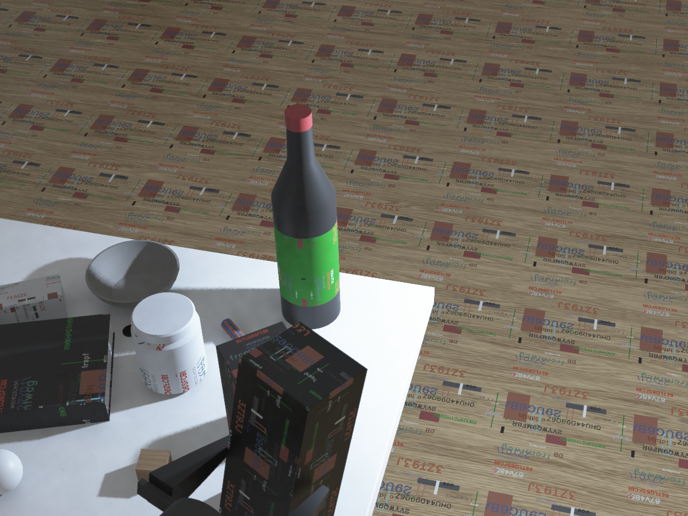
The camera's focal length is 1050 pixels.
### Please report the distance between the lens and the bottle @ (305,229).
around 1.214 m

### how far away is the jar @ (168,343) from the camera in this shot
around 1.188 m

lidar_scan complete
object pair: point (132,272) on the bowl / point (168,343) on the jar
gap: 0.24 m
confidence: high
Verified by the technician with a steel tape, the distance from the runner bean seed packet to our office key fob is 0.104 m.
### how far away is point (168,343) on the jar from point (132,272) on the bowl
0.24 m

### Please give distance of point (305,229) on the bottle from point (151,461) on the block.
around 0.307 m

